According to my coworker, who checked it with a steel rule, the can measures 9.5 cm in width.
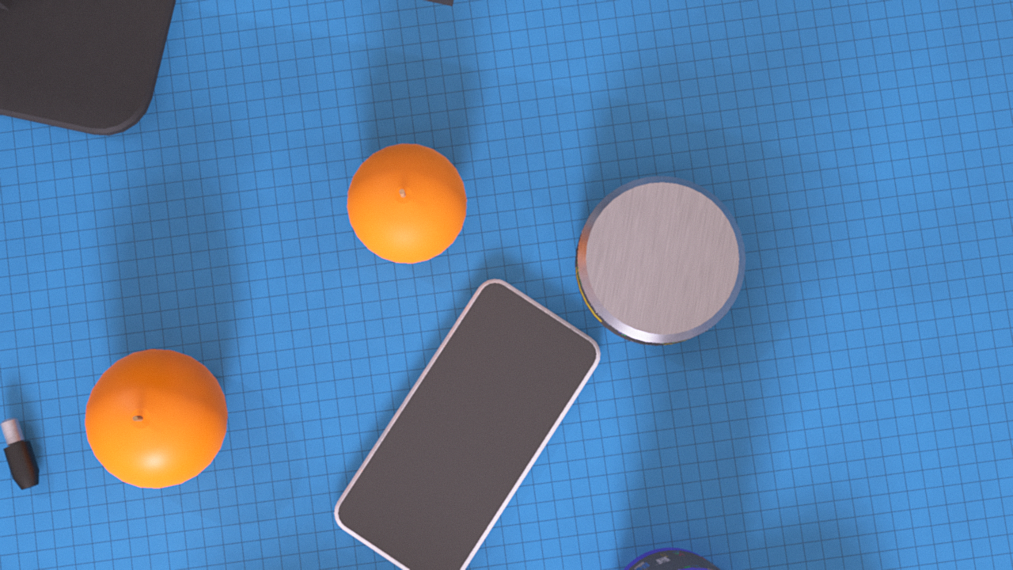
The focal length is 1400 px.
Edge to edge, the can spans 9.5 cm.
